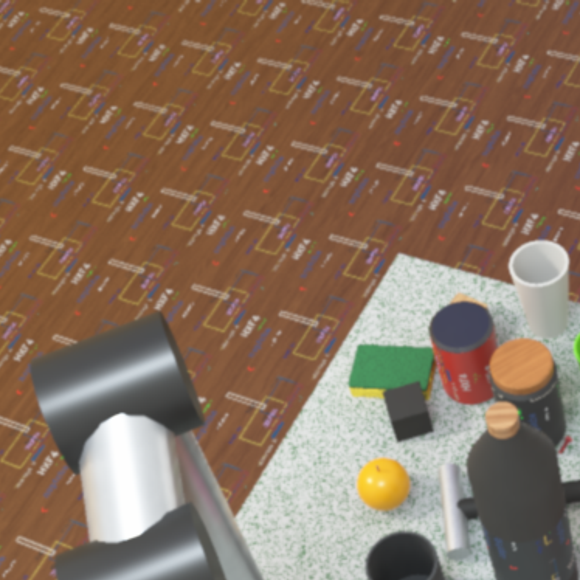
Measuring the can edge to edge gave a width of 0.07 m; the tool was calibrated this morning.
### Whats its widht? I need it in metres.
0.07 m

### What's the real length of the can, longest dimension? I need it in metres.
0.12 m

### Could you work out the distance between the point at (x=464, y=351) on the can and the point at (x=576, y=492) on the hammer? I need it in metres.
0.19 m

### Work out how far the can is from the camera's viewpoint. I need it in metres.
1.67 m

